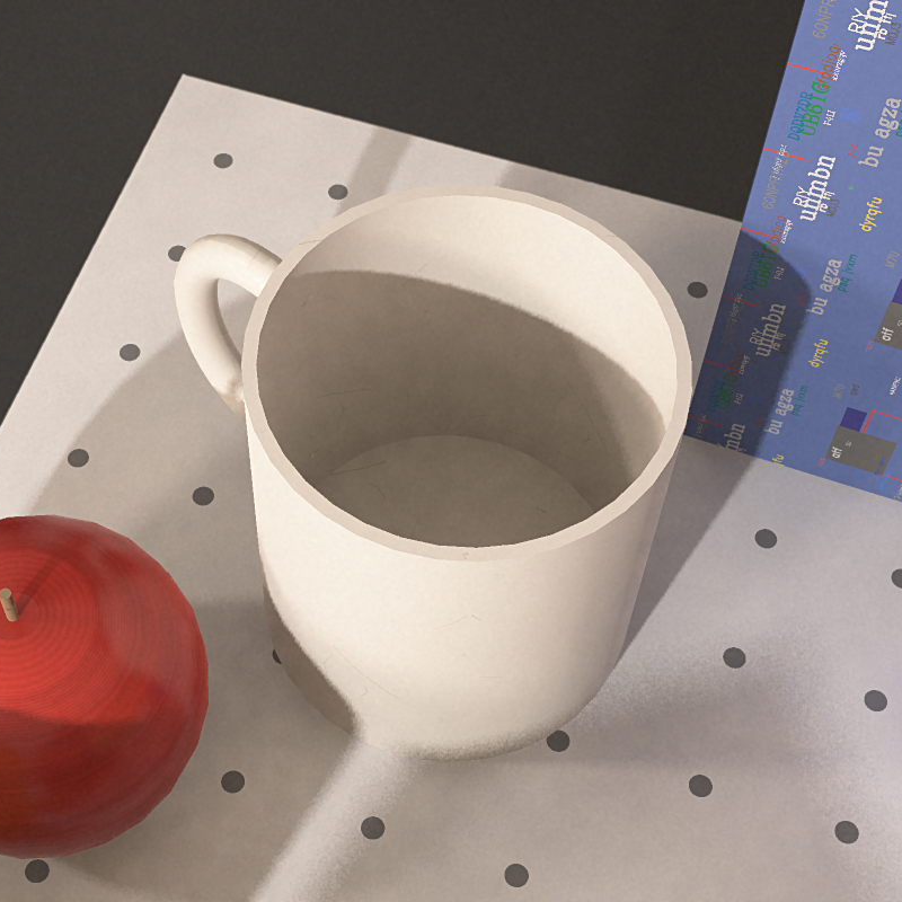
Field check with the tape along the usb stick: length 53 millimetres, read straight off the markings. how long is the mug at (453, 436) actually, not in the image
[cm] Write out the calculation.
Depth ≈ 41.8 cm
Opposite edges: (394, 193), (549, 735)
Apparent size = sqrt((549 - 394)^2 + (735 - 193)^2) = 564 px
Focal length ≈ 1880 px
True size = depth * apparent size / focal length = 41.8 * 564 / 1880 = 12.5 cm
